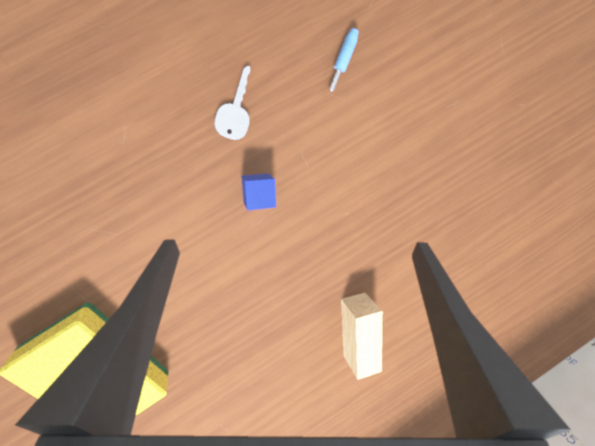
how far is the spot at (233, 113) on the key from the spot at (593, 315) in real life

Around 63.6 cm

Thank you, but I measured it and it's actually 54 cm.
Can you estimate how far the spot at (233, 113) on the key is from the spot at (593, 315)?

54 cm

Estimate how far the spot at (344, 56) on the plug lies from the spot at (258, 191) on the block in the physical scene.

Around 10.7 cm

